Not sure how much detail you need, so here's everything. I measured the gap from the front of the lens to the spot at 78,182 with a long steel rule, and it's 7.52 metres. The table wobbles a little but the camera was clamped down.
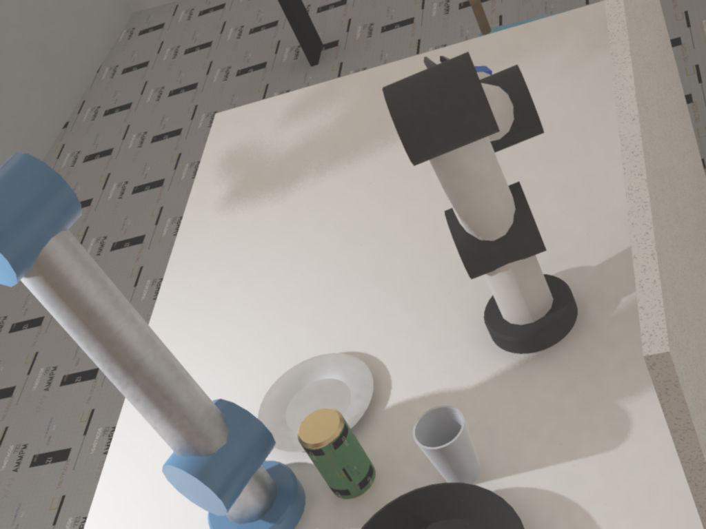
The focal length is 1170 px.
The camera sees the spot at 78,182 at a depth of 7.52 metres.
